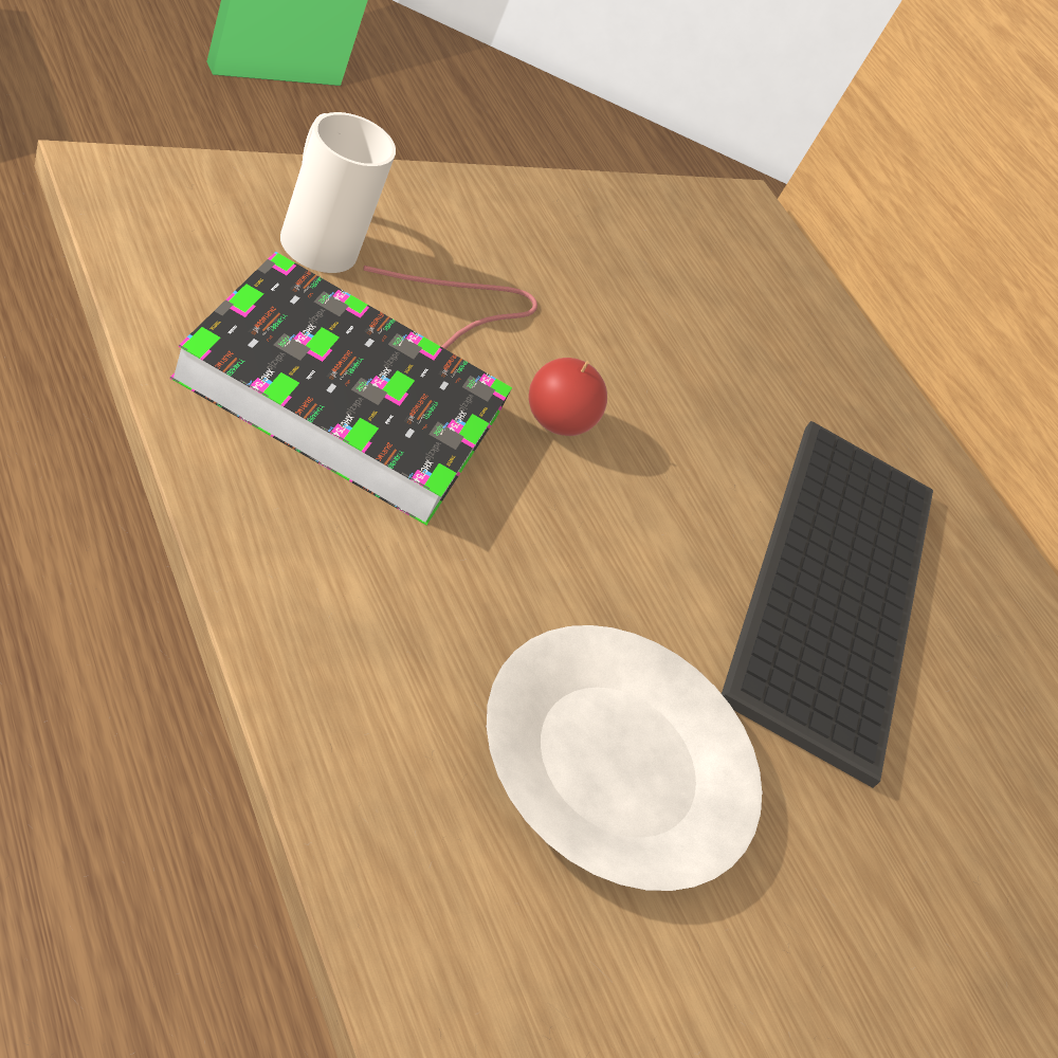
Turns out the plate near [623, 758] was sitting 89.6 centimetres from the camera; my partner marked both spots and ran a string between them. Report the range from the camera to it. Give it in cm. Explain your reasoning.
Distance from the camera ≈ 89.6 cm (your figure)
Answer: 89.6 cm
